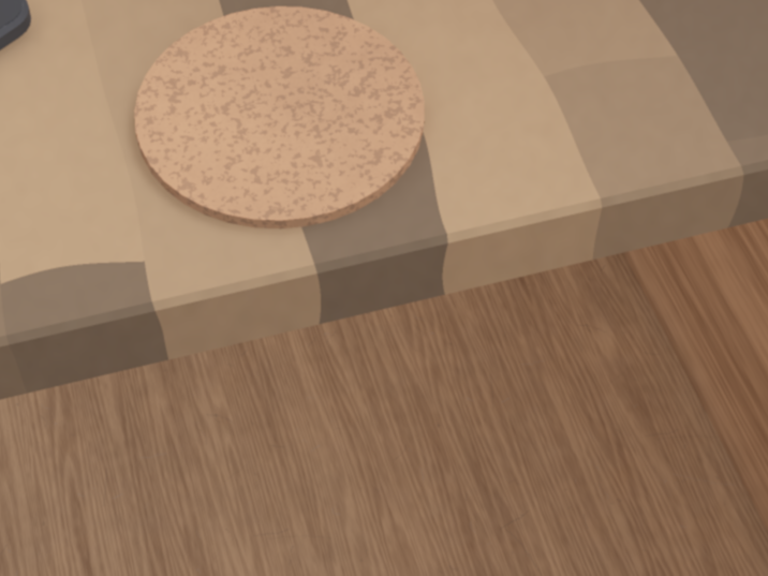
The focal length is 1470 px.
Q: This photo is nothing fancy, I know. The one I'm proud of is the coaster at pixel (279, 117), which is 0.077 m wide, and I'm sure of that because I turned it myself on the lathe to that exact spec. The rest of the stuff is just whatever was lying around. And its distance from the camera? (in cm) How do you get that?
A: Physical span = 7.7 cm, as given
Edges: (135, 117), (423, 117)
Span in the image = 423 − 135 = 288 px
Depth = focal length × physical span ÷ span in the image = 1470 × 7.7 ÷ 288 = 39.3 cm
